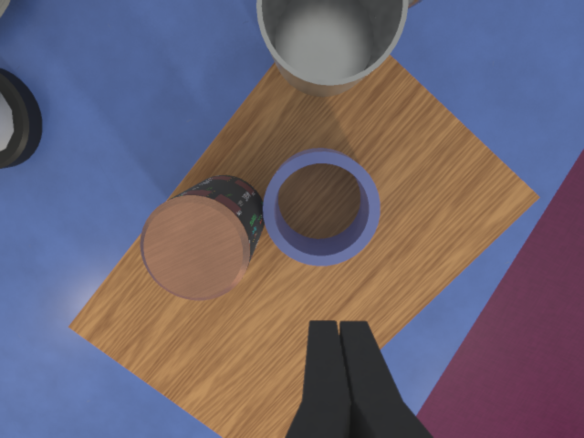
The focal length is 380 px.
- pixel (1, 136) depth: 31.6 centimeters
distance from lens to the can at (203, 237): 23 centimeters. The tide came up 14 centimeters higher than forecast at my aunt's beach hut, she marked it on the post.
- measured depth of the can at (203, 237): 23 centimeters
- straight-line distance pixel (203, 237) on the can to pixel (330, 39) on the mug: 18 centimeters
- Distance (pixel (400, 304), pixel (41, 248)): 32.9 centimeters
